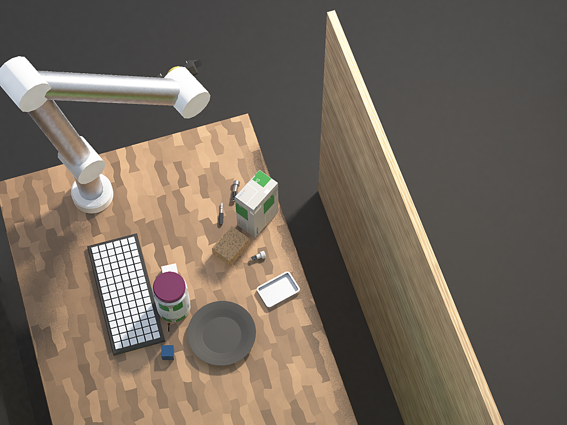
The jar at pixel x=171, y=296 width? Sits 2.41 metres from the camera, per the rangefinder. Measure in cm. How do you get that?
Depth = 241.0 cm, as given
Endpoints: (154, 300), (188, 293)
Span in pixels = sqrt((188 - 154)^2 + (300 - 293)^2) = 35 px
Focal length: about 1190 px
Actual span = depth * span in pixels / focal length = 241.0 * 35 / 1190 = 7.1 cm
